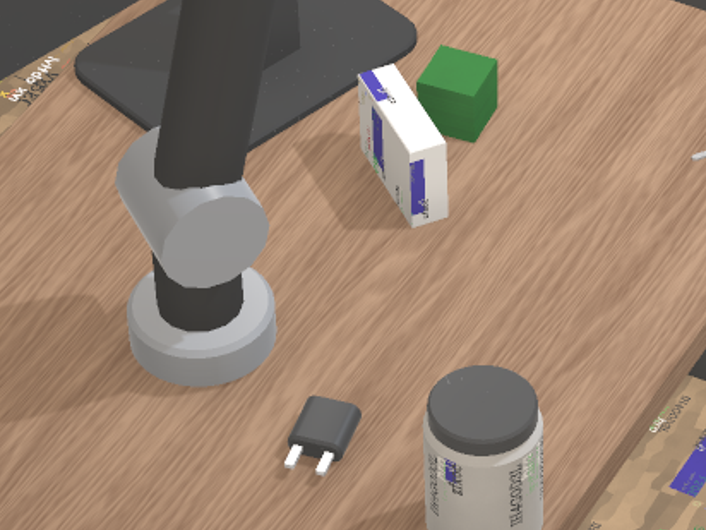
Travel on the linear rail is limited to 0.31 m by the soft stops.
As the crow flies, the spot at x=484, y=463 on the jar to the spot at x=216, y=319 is 0.27 m.
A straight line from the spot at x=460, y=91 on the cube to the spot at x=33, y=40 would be 0.31 m long.
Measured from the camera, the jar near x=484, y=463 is 2.43 m away.
